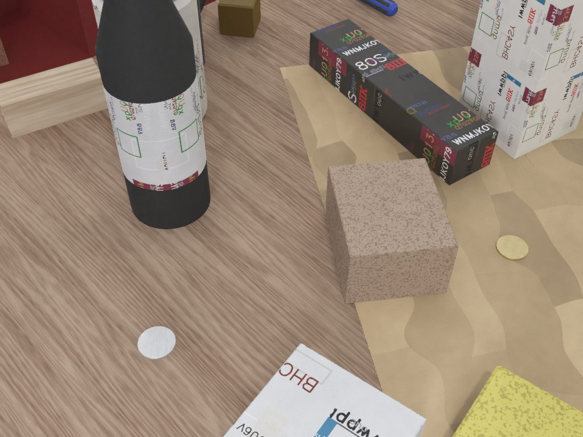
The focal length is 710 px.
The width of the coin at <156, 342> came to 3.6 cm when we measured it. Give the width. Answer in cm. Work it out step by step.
Real span = 3.6 cm (from the question)
No estimate is needed, so the answer is 3.6 cm.
